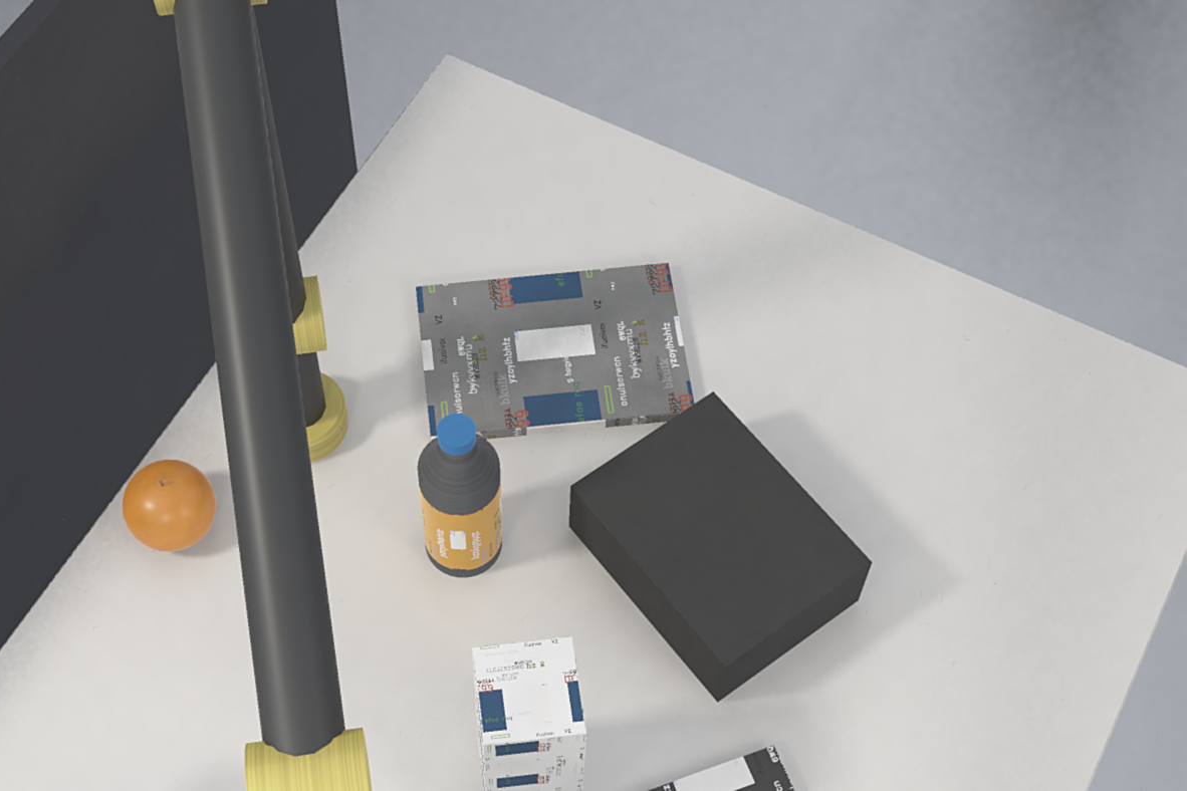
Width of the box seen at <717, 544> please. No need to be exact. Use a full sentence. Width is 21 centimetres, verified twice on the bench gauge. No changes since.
The width across the box seen at <717, 544> works out to 21 centimetres.
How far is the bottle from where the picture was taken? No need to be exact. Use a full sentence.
Relative to the camera, the bottle sits at a depth of 147 centimetres.
